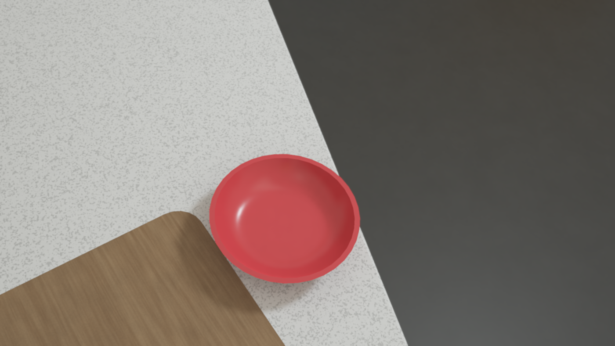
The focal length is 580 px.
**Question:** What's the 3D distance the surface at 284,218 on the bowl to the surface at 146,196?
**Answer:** 0.082 metres

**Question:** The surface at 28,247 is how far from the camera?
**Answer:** 0.315 metres

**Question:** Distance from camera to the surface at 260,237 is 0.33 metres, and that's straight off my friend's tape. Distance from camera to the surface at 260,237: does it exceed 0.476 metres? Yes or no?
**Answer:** no

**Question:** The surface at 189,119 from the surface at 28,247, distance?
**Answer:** 0.125 metres

